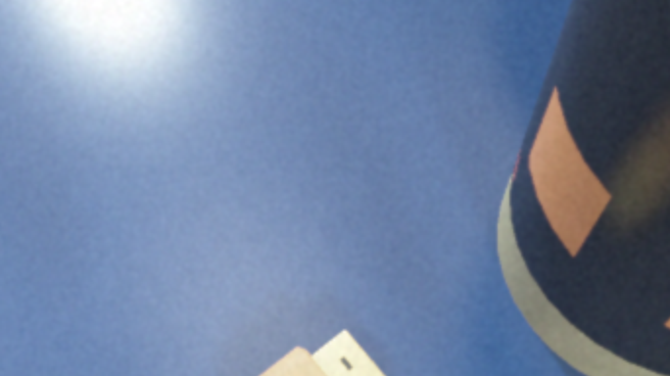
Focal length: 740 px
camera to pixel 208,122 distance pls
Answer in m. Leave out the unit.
0.17
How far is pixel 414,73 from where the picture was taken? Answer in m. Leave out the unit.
0.175
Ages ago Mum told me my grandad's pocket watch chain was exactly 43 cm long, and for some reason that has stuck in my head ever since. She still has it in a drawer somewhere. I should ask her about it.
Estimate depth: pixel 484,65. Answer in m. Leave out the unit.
0.175
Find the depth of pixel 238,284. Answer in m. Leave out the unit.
0.15
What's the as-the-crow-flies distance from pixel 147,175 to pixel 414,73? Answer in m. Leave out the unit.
0.066
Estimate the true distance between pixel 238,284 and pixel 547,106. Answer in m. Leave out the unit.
0.072
